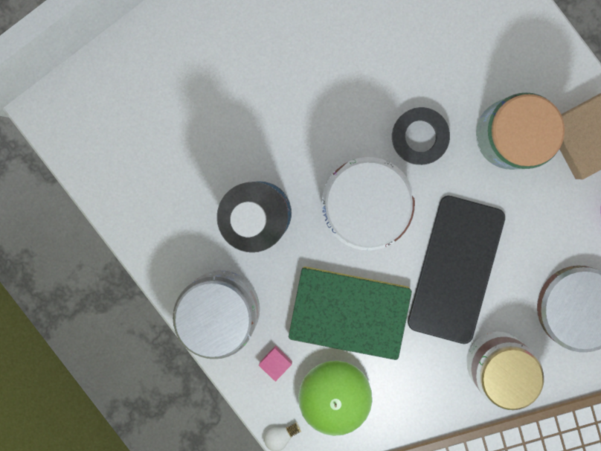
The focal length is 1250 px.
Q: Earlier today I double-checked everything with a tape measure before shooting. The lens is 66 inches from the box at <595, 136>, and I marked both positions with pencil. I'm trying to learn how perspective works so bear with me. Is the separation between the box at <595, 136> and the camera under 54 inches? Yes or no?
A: no
